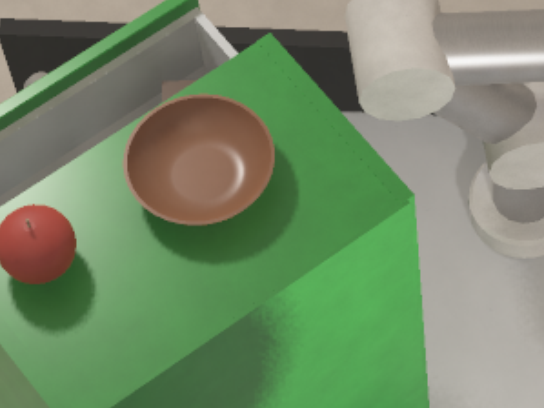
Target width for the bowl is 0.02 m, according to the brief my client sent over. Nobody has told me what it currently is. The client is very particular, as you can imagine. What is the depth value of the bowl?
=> 1.98 m.
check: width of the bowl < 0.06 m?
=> No.
